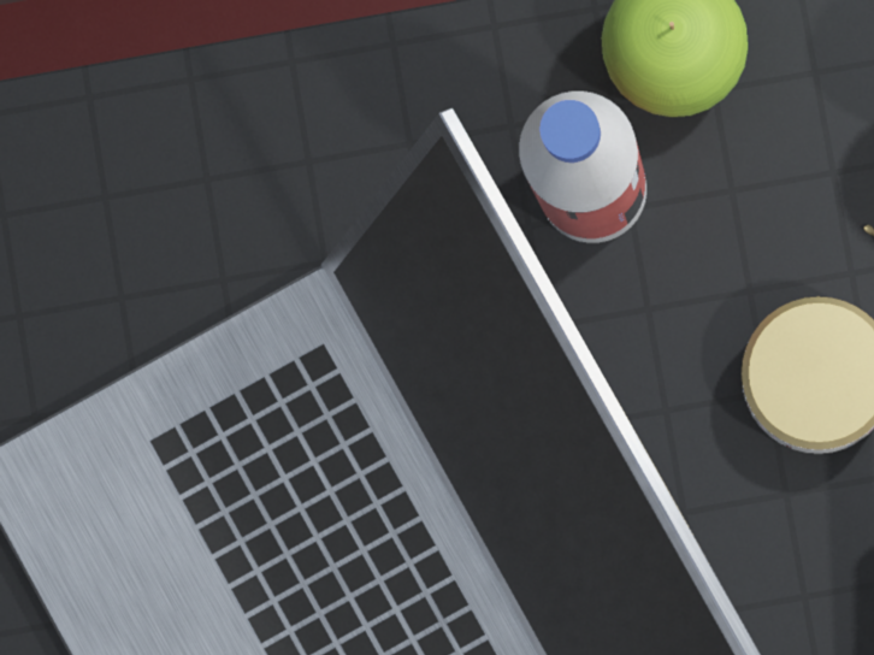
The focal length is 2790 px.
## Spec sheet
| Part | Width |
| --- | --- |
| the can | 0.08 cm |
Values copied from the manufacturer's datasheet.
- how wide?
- Roughly 0.08m. The 0.08 cm figure must have the wrong number or unit.
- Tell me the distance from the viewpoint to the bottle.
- Approx. 1.43m.
